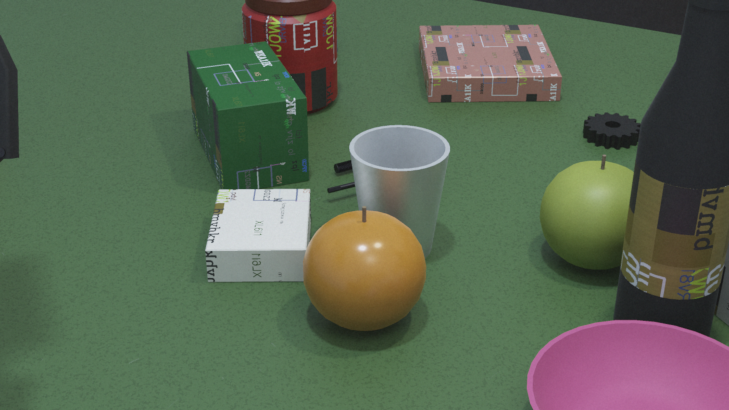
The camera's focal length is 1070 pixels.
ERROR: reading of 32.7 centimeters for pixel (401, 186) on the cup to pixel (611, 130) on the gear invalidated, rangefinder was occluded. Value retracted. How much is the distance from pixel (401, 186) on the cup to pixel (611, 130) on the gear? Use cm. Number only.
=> 27.2
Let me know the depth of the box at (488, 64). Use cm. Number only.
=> 98.6
